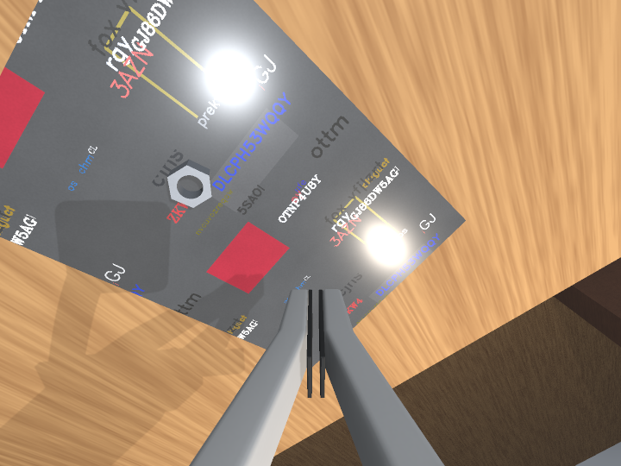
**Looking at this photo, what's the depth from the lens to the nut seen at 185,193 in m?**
Roughly 0.138 m from the viewpoint.

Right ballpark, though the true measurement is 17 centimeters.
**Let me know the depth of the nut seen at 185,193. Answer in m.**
0.17 m.

